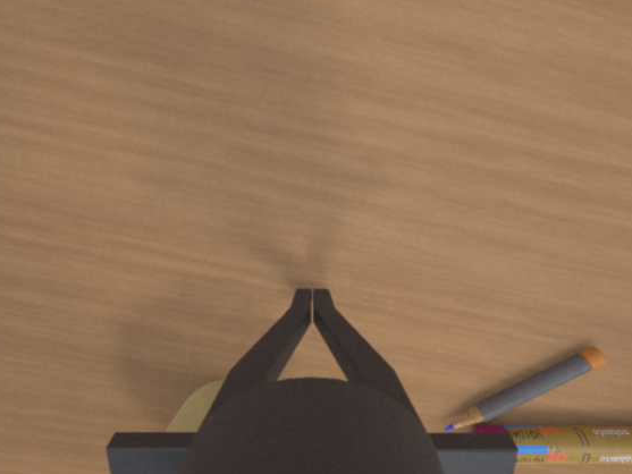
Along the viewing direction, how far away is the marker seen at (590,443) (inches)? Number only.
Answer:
8.2
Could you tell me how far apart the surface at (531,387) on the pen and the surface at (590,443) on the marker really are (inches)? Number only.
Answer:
1.7
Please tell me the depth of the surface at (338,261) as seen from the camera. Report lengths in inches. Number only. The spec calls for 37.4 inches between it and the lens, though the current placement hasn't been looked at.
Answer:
7.4
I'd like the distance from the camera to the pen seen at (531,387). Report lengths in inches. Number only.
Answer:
8.1
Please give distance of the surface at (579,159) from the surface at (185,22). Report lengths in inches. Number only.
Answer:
7.1
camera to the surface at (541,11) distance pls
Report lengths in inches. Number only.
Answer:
6.3
